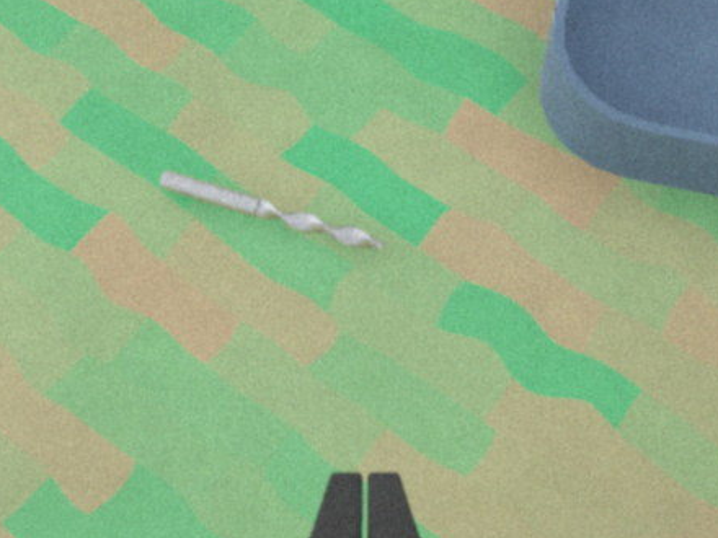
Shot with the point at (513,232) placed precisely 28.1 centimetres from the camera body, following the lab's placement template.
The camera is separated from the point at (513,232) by 28.1 centimetres.
